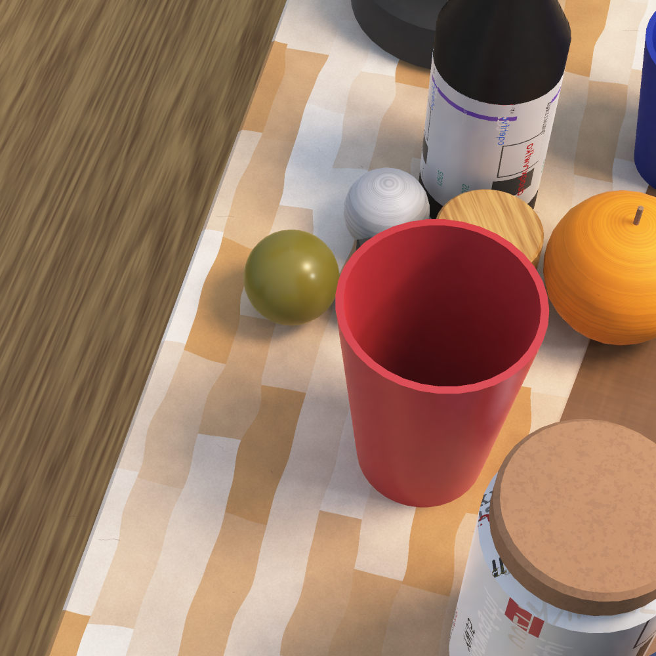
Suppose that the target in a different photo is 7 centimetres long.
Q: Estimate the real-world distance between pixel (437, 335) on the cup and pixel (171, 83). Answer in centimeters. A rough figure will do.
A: 118 centimetres
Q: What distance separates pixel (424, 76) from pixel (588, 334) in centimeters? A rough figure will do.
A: 19 centimetres
